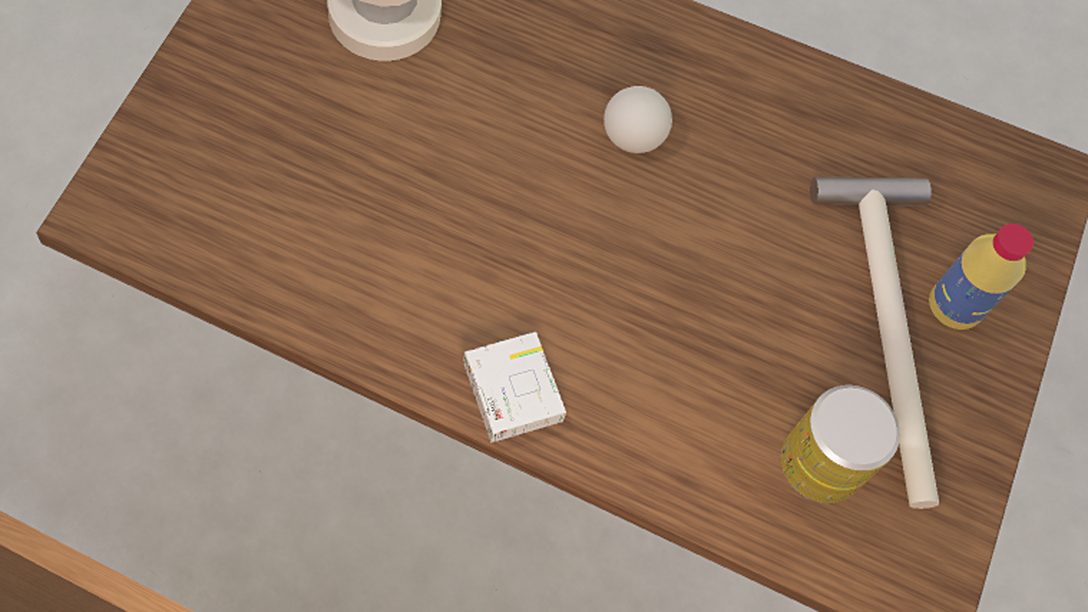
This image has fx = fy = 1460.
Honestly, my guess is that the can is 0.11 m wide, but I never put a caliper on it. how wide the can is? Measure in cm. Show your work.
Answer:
Distance ≈ 121.8 cm
Endpoints: (807, 413), (870, 475)
Apparent span = sqrt((870 - 807)^2 + (475 - 413)^2) = 88 px
Physical span = distance * apparent span / focal length = 121.8 * 88 / 1460 = 7.3 cm
